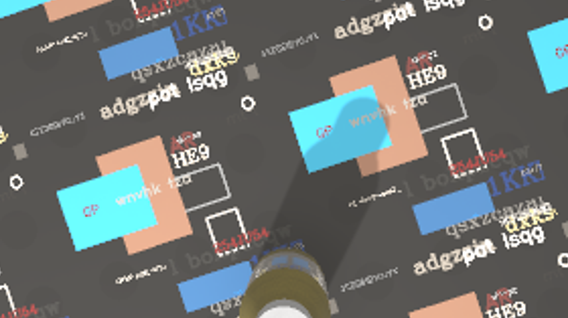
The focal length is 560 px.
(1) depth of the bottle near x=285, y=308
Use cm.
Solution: 26.6
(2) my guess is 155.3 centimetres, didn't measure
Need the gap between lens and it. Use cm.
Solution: 26.6
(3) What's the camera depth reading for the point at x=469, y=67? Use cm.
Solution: 36.2
